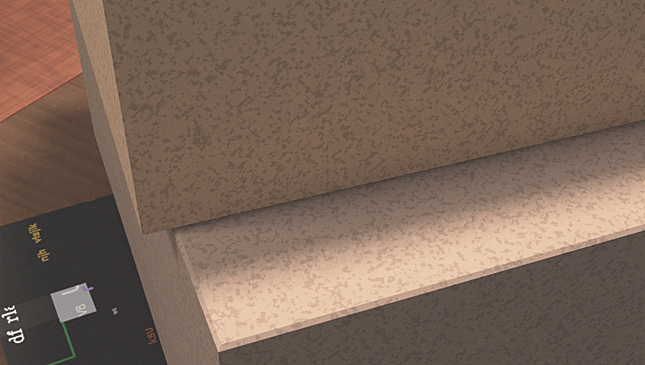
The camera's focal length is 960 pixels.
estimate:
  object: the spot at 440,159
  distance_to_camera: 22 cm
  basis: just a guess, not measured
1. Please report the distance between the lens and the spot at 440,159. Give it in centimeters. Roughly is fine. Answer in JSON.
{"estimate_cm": 19}
